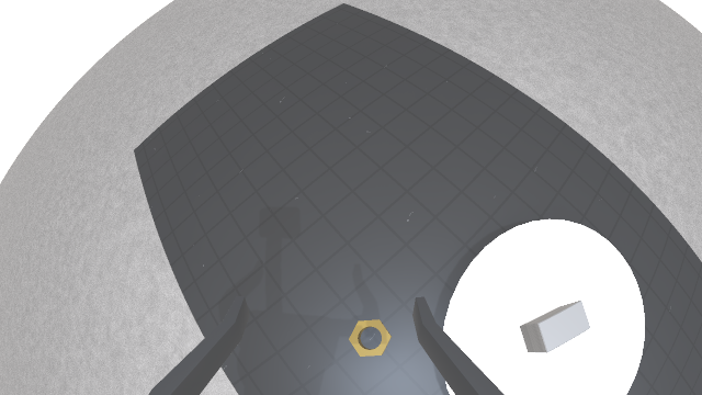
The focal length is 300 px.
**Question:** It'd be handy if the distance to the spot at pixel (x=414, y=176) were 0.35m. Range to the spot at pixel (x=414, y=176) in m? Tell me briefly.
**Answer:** I'd estimate 0.321m.

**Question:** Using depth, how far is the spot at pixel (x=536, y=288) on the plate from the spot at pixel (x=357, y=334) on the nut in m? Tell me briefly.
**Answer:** Around 0.176m.

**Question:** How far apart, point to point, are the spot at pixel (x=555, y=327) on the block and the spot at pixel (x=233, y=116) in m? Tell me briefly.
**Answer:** It comes to 0.473m.

